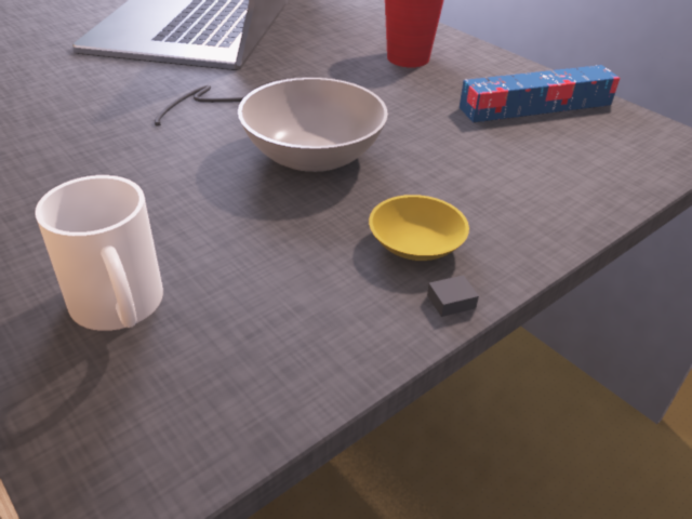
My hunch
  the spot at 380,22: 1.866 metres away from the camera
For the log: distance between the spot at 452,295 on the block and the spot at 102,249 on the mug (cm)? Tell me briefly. Approximately 26.4 centimetres.
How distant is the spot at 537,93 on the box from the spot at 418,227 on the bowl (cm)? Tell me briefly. I'd say 28.5 centimetres.
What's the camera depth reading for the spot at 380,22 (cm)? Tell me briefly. Around 100.4 centimetres.
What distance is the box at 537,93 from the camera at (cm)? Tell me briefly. Around 76.4 centimetres.
